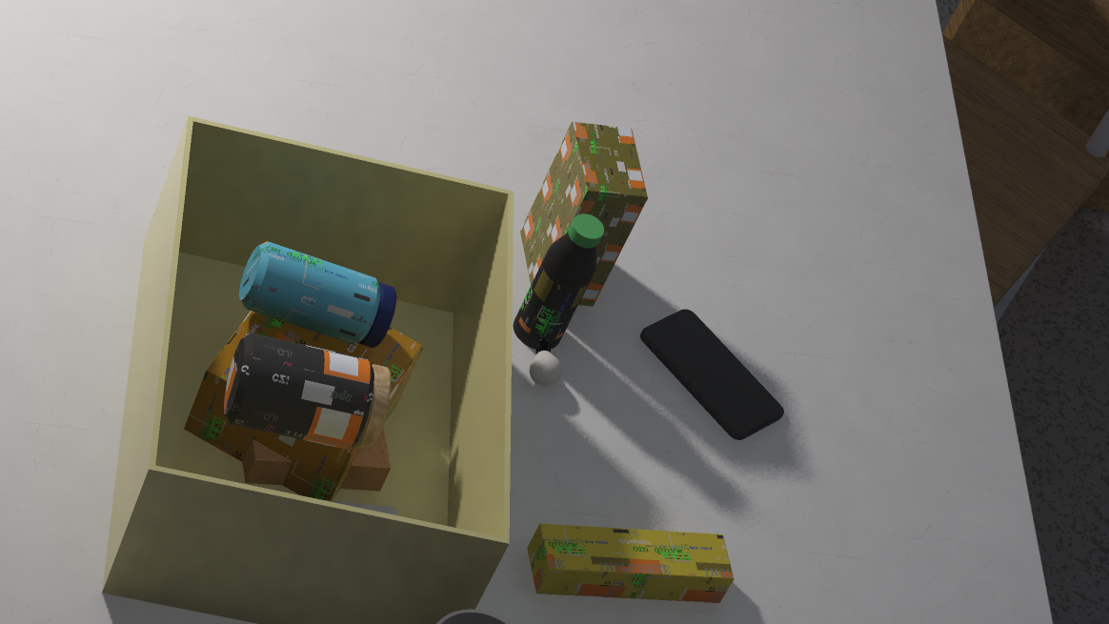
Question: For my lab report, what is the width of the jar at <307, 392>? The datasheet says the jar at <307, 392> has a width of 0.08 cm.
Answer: I think there's been a mix-up: it looks like 0.08 metres, not 0.08 cm.

